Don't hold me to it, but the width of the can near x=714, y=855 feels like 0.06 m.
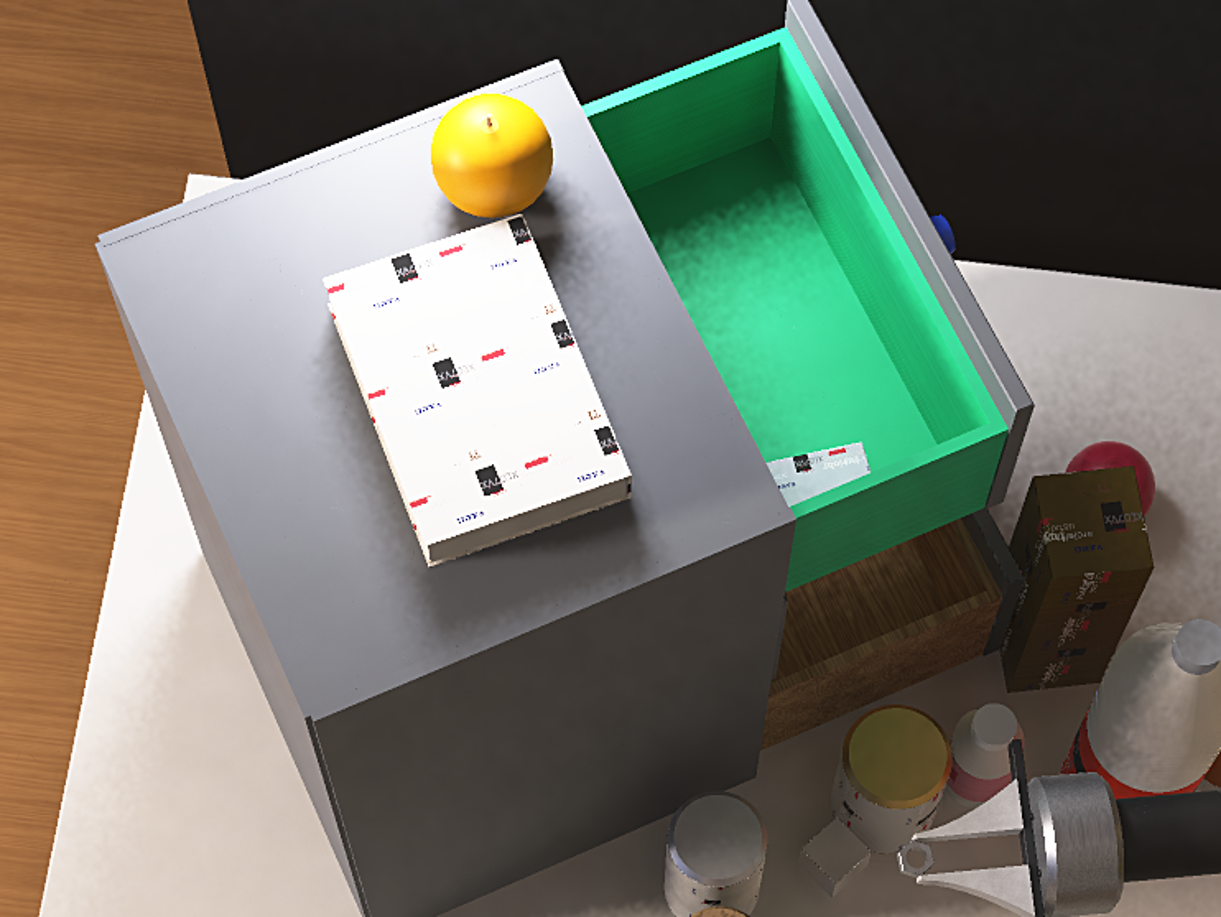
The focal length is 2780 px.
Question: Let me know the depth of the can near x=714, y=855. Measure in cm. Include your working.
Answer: Physical size ≈ 6.4 cm
Opposite edges: (667, 854), (764, 860)
Apparent size = sqrt((764 - 667)^2 + (860 - 854)^2) = 97 px
Depth = focal length * physical size / apparent size = 2780 * 6.4 / 97 = 183.4 cm
